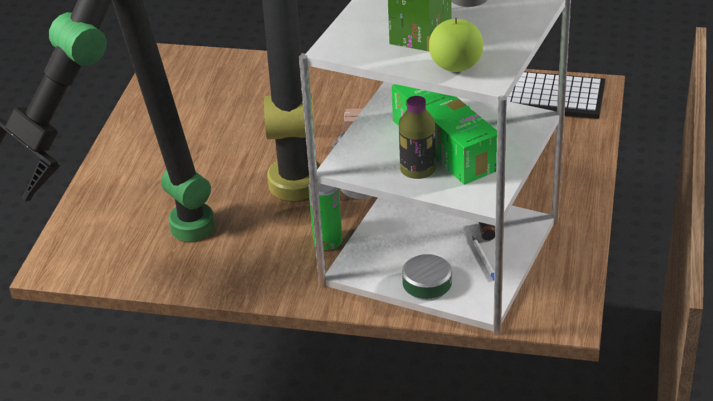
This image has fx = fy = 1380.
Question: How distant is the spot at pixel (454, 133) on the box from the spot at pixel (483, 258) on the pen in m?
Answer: ~0.3 meters

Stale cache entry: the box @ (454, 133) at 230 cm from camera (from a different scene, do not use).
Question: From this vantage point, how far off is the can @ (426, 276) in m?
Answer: ~2.34 meters

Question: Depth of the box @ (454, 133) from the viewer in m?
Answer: ~2.21 meters

